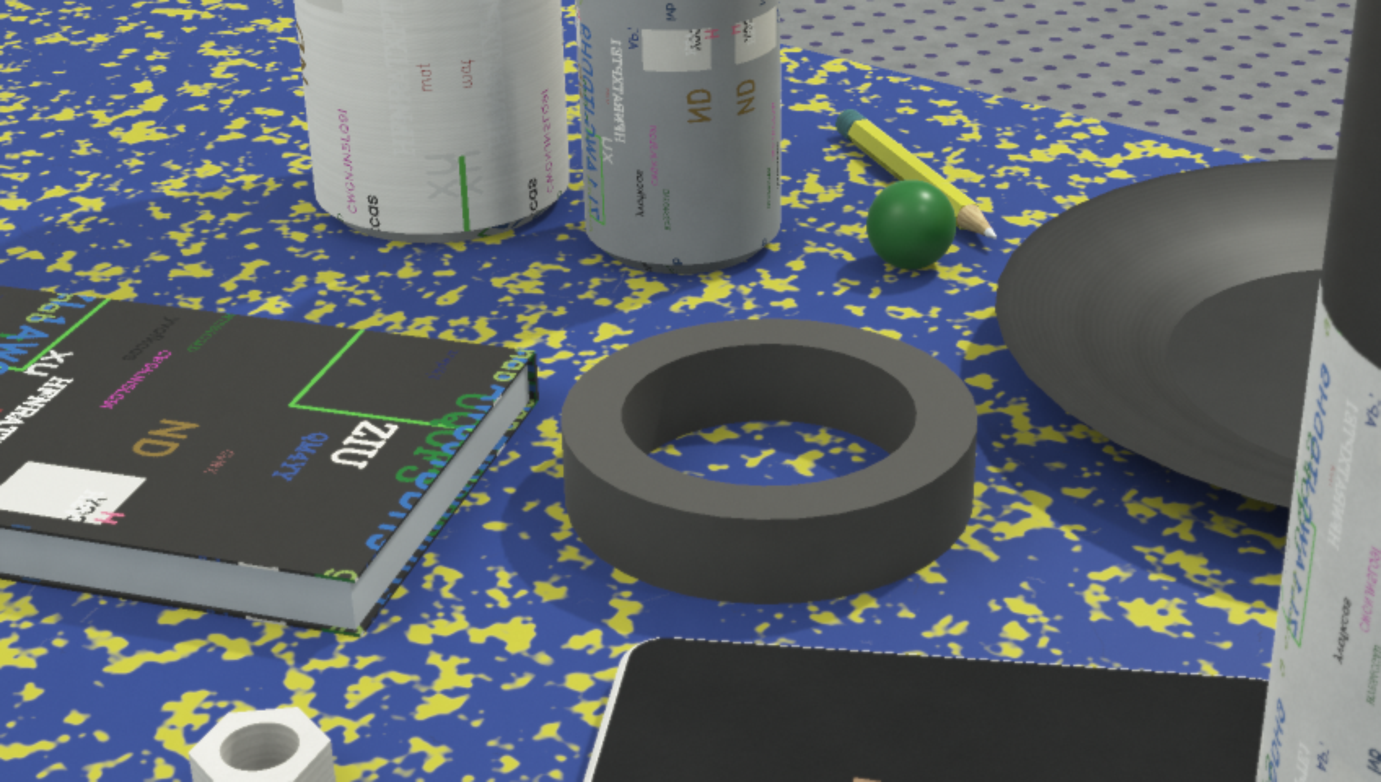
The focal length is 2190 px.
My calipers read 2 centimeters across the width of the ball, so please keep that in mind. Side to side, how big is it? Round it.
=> 2 centimeters
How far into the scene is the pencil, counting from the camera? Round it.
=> approx. 55 centimeters
